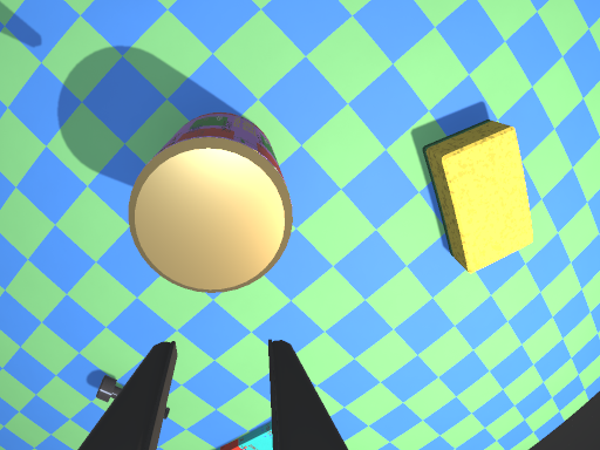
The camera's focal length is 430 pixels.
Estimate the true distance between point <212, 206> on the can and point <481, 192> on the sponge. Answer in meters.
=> 0.19m
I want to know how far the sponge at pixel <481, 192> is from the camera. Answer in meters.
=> 0.277m
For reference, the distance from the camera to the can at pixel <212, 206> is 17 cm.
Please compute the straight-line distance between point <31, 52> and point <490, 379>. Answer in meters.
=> 0.473m
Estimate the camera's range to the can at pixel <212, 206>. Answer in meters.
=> 0.17m
